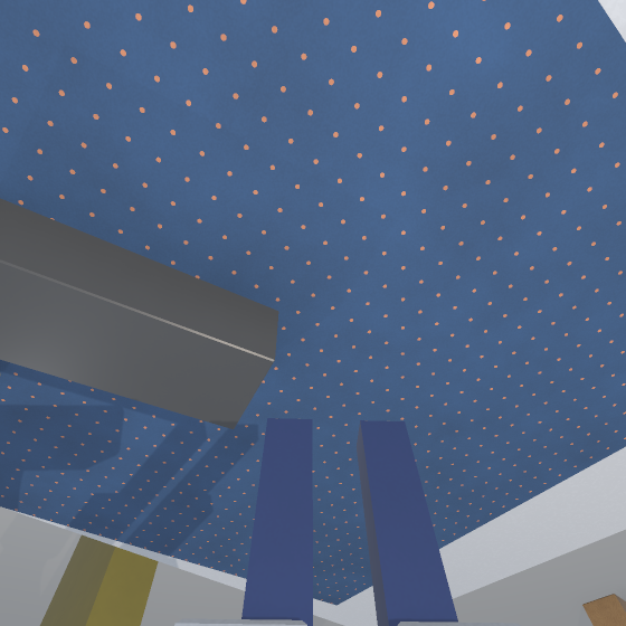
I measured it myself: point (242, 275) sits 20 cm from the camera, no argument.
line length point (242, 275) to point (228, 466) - 16.4 cm
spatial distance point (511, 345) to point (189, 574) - 278.2 cm
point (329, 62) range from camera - 15 cm
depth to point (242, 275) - 20 cm
